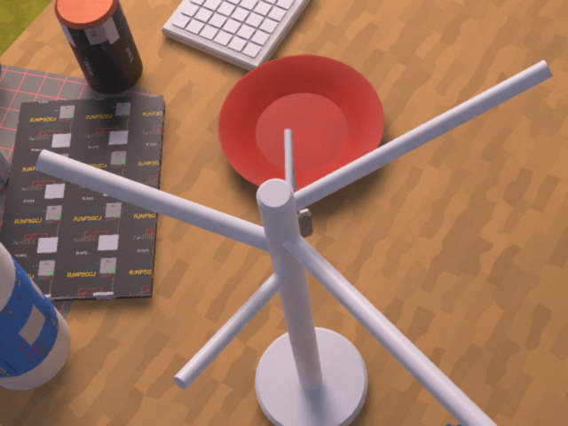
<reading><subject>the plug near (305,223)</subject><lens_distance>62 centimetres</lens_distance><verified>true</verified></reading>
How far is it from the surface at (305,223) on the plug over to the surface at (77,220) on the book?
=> 22.2 centimetres
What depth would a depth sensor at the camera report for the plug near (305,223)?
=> 62 centimetres
